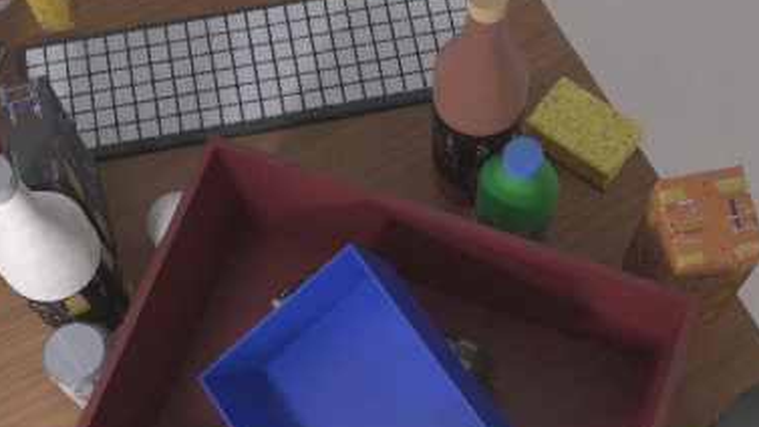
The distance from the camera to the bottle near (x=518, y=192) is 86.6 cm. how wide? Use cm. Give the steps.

Distance ≈ 86.6 cm, as given
Endpoints: (480, 177), (557, 196)
Size in pixels = √((557 − 480)² + (196 − 177)²) = 79 px
Focal length ≈ 1280 px
True size = distance × size in pixels ÷ focal length = 86.6 × 79 ÷ 1280 = 5.3 cm
